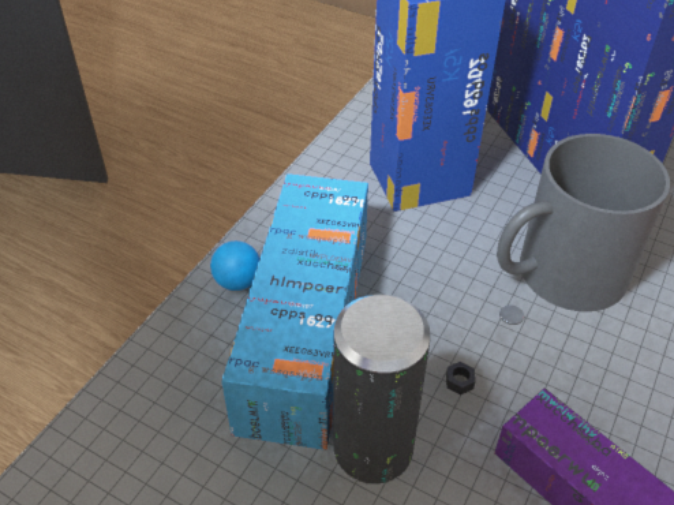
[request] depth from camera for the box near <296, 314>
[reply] approximately 509 mm
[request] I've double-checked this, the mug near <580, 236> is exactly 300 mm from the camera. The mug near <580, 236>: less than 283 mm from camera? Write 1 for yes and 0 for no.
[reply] 0
